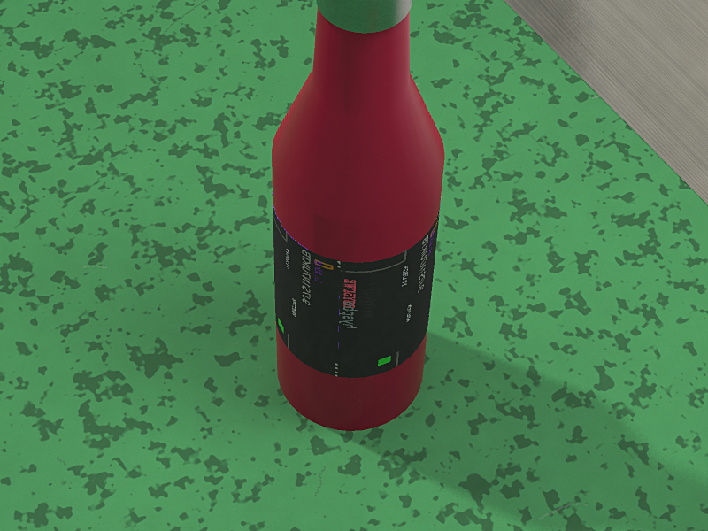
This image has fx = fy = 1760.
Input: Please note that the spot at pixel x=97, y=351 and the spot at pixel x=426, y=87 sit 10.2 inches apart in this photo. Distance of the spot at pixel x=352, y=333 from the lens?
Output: approximately 32.6 inches
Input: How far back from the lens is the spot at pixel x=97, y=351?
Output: approximately 36.4 inches
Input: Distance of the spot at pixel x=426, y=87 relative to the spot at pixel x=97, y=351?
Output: 10.2 inches
